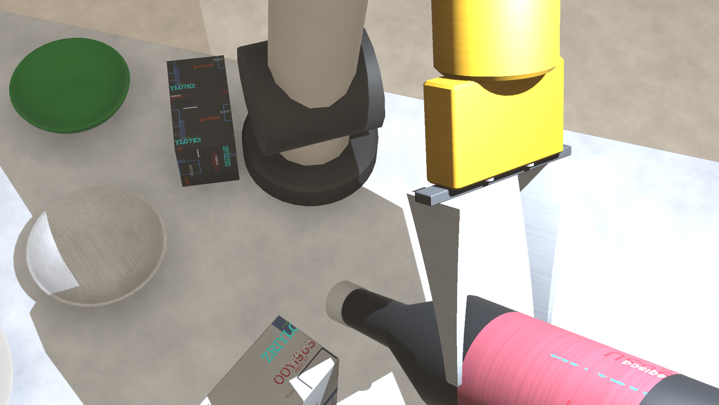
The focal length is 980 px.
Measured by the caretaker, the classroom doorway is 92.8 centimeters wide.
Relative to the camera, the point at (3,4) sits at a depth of 221.9 centimeters.
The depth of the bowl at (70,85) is 109 centimeters.
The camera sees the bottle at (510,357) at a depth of 55.2 centimeters.
